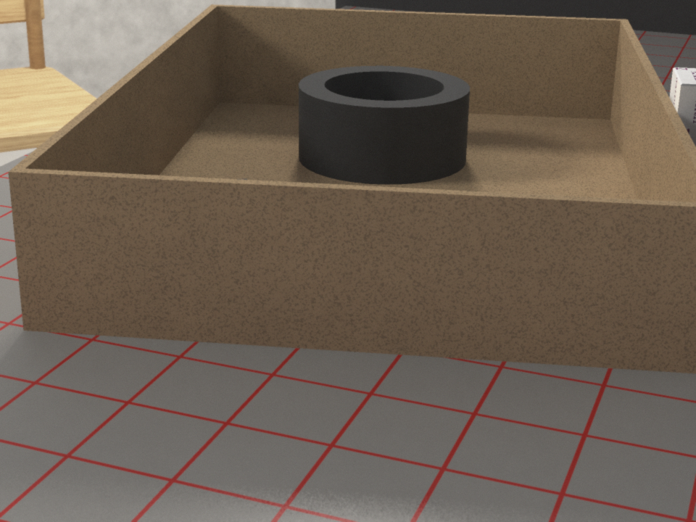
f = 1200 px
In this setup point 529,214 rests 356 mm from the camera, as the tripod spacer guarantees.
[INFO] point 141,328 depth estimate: 385 mm.
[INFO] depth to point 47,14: 2522 mm.
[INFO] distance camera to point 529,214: 356 mm.
